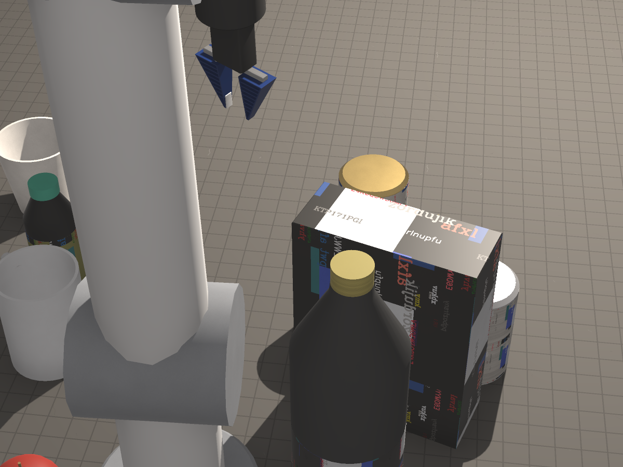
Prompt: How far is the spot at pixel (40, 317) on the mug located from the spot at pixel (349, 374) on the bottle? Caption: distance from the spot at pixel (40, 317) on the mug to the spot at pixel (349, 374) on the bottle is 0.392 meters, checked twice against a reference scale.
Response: 0.392 meters

